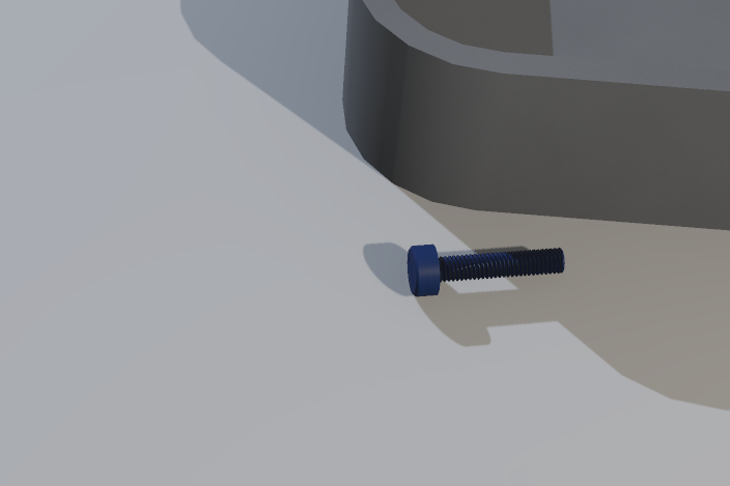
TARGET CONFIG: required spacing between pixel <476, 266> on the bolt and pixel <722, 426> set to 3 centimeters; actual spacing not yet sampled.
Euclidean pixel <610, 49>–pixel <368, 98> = 8 centimeters
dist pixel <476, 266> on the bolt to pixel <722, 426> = 6 centimeters
